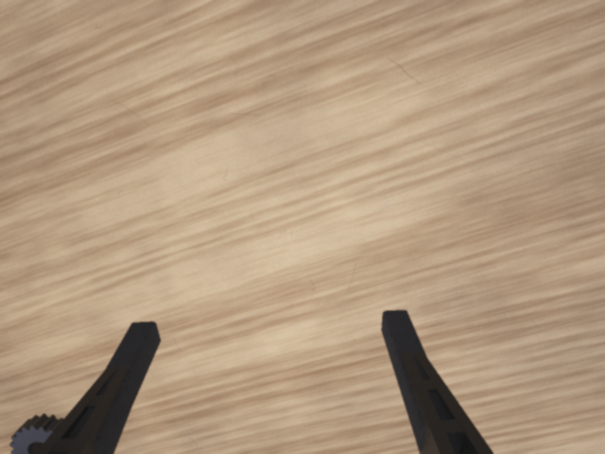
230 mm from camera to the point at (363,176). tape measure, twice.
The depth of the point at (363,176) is 230 mm.
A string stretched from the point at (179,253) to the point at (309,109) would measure 129 mm.
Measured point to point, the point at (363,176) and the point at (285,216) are 56 mm apart.
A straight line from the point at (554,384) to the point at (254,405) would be 217 mm long.
